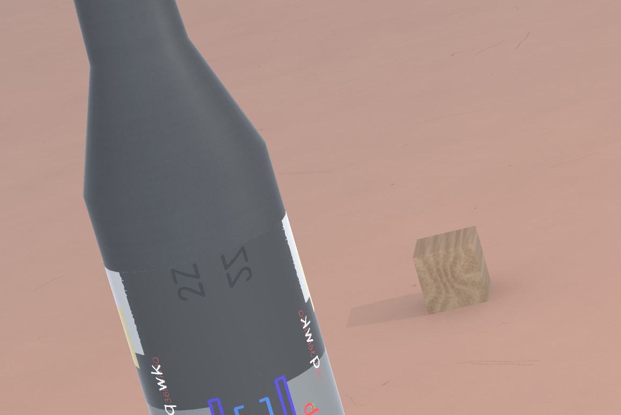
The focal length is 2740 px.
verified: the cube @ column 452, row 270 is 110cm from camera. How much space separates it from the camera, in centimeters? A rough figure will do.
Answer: 110cm.
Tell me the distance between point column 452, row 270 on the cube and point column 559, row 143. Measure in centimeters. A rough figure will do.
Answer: I get 23cm.
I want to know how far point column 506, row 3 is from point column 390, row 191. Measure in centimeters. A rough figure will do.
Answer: 38cm
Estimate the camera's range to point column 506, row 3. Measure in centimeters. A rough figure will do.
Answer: That's 167cm.
